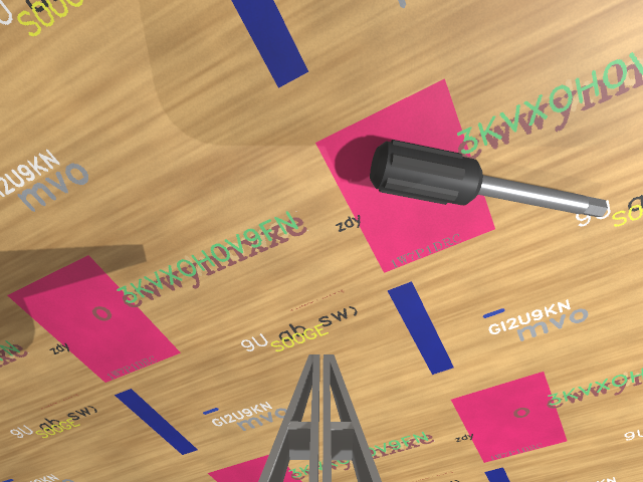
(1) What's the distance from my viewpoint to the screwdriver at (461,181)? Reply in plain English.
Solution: The camera is 17.5 cm from the screwdriver at (461,181).
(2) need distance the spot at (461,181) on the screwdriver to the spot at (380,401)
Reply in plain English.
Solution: It comes to 16.9 cm.
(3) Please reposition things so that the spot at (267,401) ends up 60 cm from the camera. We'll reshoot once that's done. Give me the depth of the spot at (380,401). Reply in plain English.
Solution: It's roughly 28 cm from the lens.
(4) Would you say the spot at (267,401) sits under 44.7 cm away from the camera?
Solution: Yep.
